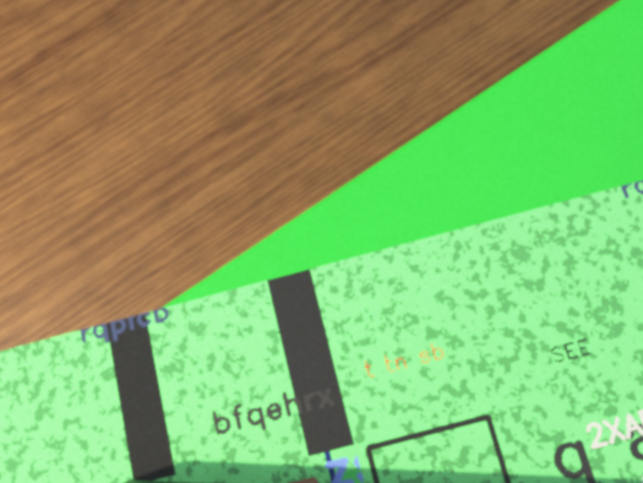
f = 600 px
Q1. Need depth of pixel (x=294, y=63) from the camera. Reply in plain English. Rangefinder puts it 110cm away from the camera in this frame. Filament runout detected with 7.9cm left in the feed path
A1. Relative to the camera, pixel (x=294, y=63) sits at a depth of 110cm.

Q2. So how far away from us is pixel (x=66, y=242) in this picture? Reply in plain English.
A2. Measured from the camera, pixel (x=66, y=242) is 106.1cm away.

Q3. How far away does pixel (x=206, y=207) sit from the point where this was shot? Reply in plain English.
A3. The distance between the lens and pixel (x=206, y=207) is 105.3cm.

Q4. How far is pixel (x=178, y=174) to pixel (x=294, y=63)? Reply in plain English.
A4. Straight-line distance, pixel (x=178, y=174) to pixel (x=294, y=63): 29.5cm.

